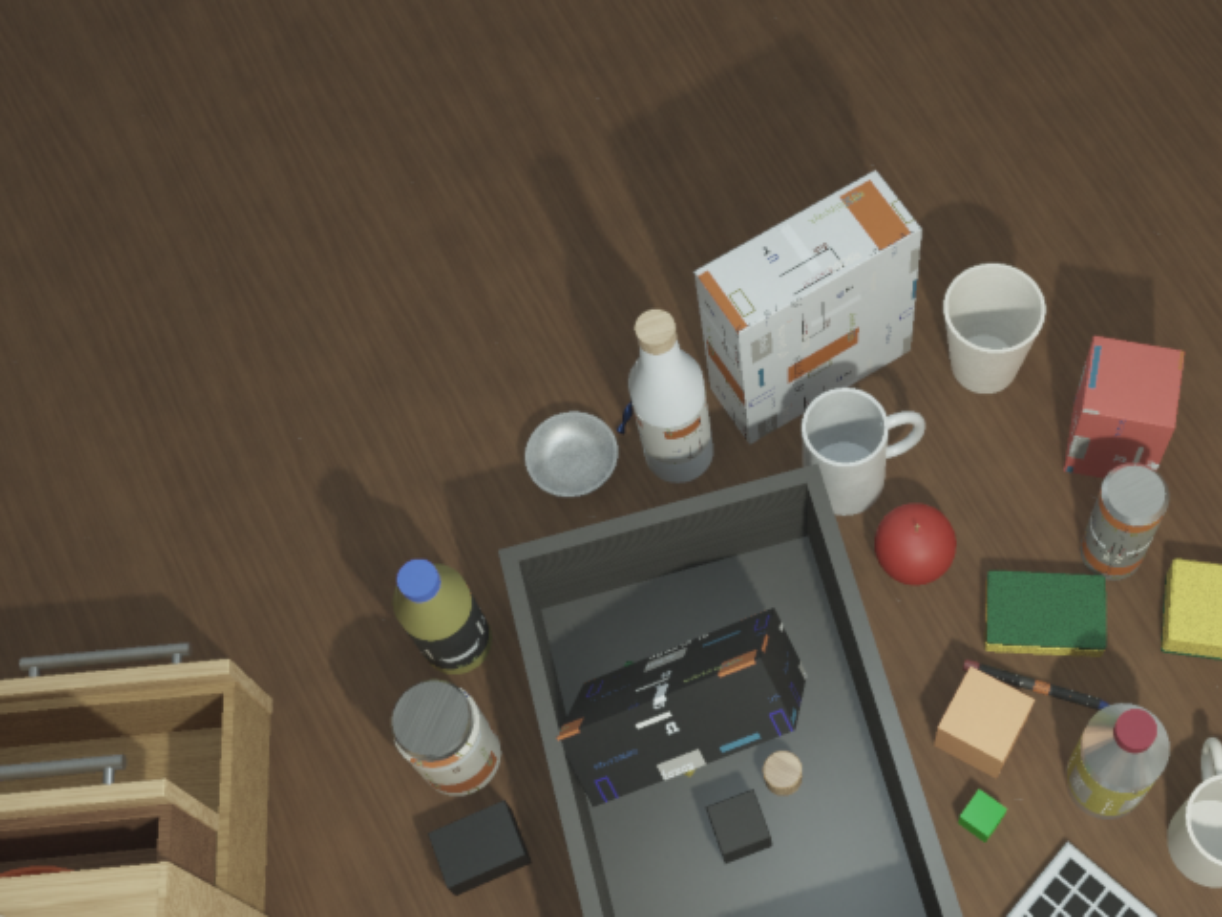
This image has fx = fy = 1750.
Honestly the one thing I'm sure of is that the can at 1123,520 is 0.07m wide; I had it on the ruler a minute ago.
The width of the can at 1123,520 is 0.07m.
